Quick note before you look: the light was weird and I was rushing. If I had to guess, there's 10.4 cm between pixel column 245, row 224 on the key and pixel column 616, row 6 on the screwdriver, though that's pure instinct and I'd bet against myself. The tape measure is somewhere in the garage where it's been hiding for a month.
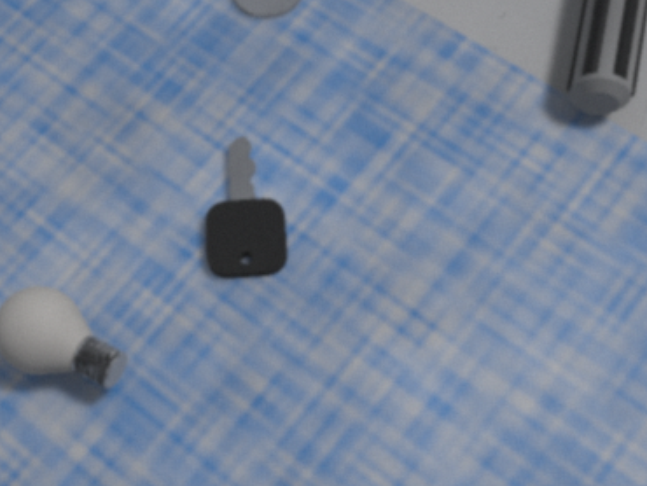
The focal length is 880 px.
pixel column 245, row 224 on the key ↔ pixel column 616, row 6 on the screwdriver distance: 13.4 cm
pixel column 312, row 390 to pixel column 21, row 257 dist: 10.3 cm
